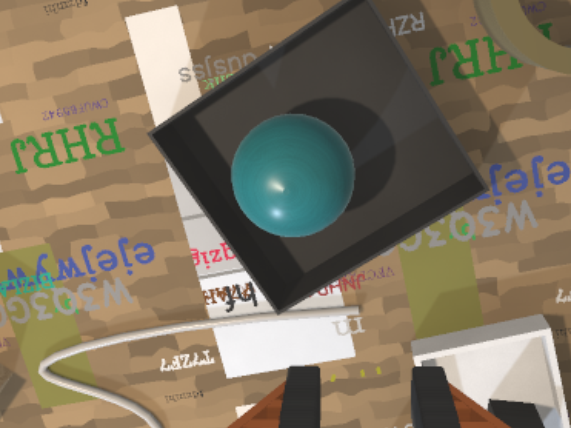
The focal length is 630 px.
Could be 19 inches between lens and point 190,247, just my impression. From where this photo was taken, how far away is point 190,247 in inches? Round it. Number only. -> 16
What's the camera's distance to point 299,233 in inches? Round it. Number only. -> 13
